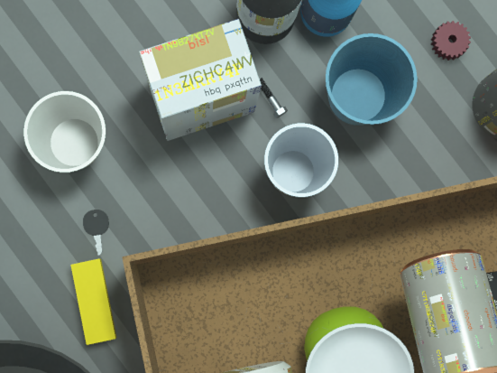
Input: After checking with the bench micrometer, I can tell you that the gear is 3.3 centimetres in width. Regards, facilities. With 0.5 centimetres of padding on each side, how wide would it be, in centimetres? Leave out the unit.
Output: 4.3
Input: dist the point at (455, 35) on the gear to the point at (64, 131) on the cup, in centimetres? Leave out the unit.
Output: 37.1
